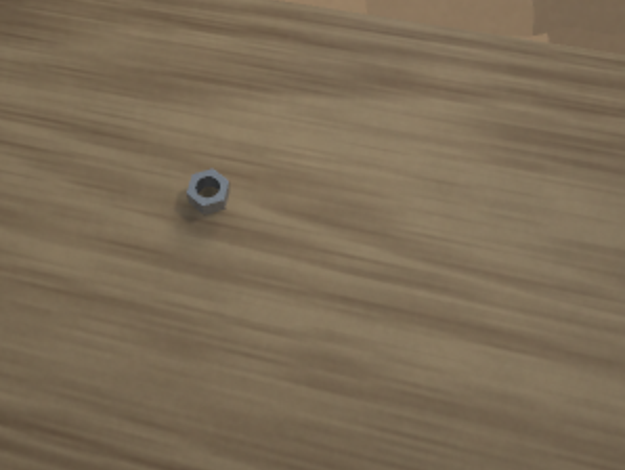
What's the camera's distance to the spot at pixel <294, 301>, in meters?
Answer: 0.185 metres
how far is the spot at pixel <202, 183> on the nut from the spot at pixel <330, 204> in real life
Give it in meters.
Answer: 0.044 metres
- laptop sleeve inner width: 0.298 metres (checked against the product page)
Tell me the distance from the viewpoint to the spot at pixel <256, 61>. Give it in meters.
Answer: 0.226 metres
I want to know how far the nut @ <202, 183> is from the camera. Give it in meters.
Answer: 0.197 metres
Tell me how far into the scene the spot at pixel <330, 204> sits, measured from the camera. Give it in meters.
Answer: 0.201 metres
